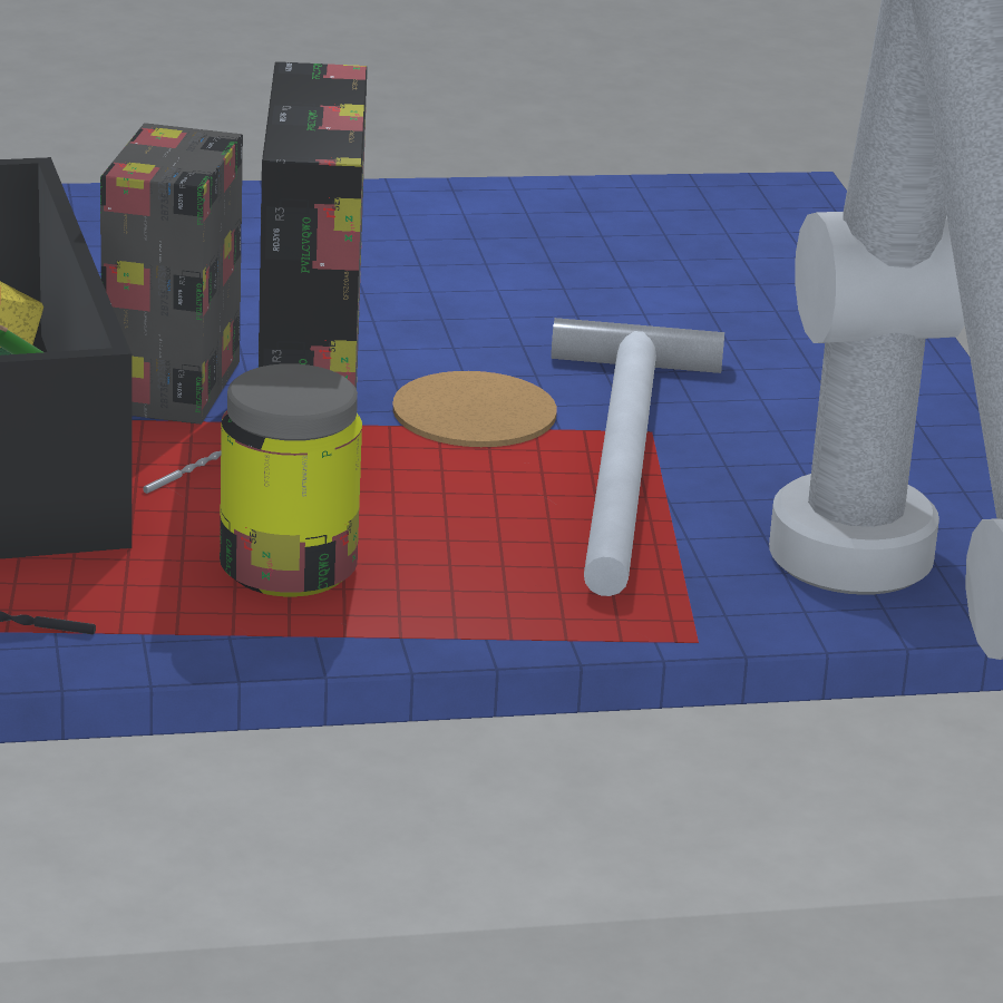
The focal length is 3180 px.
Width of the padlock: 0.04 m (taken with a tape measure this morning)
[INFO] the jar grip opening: 0.07 m
